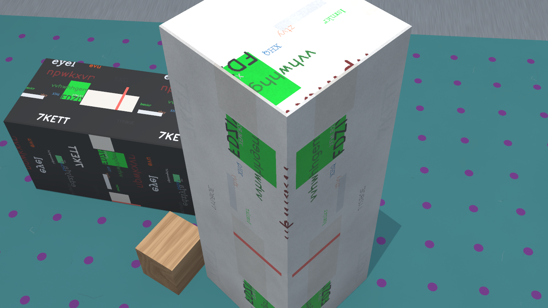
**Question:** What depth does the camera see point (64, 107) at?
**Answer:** 43 centimeters.

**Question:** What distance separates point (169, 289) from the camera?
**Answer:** 42 centimeters.

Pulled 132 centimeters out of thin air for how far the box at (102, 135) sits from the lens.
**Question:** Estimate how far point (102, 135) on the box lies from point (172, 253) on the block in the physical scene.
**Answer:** 9 centimeters.

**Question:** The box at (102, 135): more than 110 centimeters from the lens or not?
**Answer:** No.

